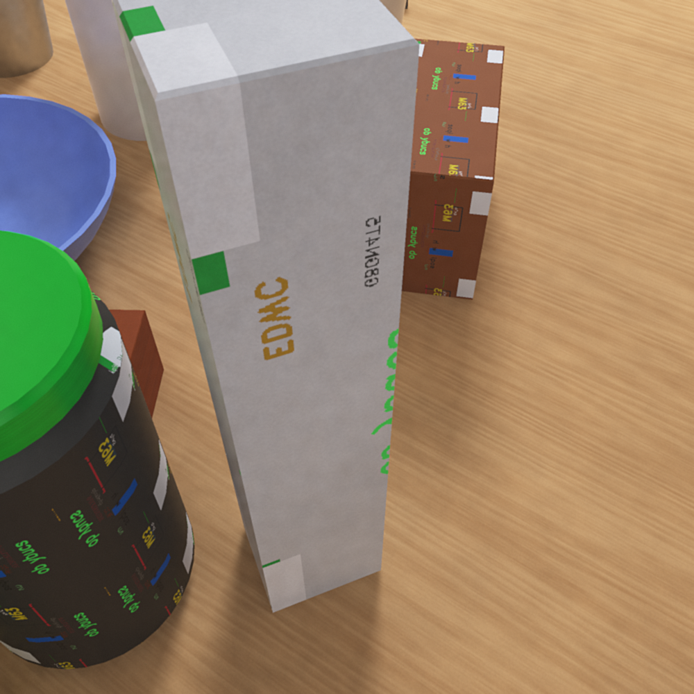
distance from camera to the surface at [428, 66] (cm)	38.4
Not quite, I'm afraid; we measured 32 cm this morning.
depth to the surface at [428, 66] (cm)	32
